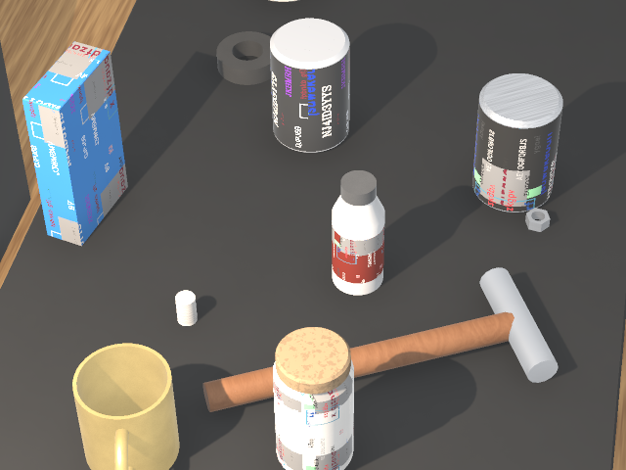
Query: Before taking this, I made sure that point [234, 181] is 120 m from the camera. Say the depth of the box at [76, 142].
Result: Roughly 1.35 m.
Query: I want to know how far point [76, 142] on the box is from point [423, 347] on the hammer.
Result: Approximately 0.345 m.
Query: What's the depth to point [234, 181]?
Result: 120 m can't be right. It looks like about 1.476 m.
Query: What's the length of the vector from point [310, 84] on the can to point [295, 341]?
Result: I'd say 0.344 m.
